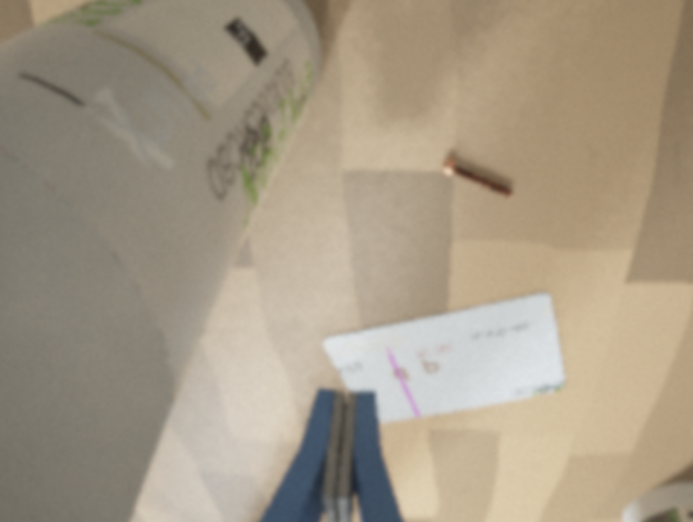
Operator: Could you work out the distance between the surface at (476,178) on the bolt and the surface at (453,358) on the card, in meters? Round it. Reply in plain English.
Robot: I'd say 0.08 meters.
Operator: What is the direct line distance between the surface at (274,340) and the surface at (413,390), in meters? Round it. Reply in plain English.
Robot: My estimate is 0.06 meters.
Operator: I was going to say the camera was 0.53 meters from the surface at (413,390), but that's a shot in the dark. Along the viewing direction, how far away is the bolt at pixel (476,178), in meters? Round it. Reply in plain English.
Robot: I'd say 0.16 meters.
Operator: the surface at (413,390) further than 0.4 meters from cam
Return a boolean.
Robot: False
